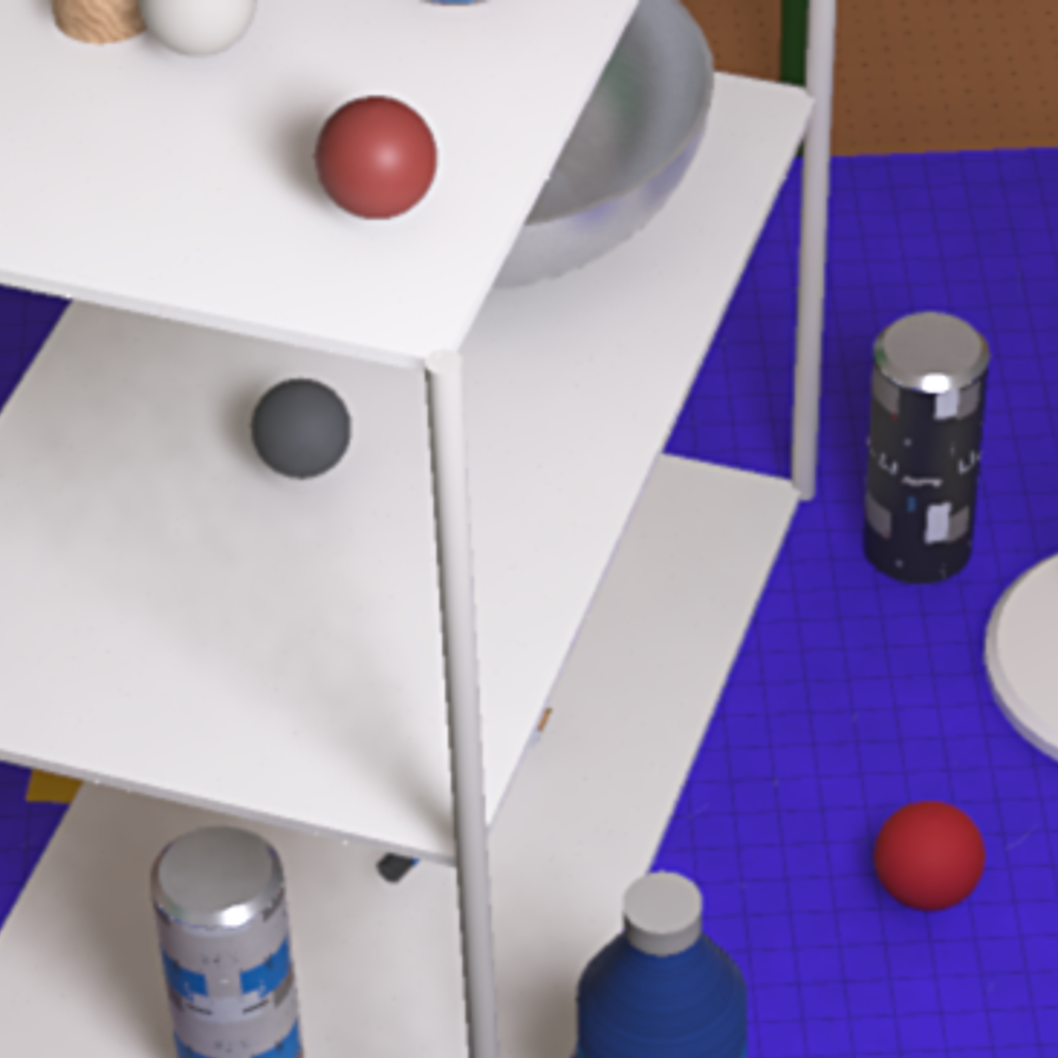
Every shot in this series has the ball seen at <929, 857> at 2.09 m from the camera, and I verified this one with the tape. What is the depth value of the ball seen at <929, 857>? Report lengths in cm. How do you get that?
Distance from the camera = 209.0 cm (as stated)
Answer: 209.0 cm
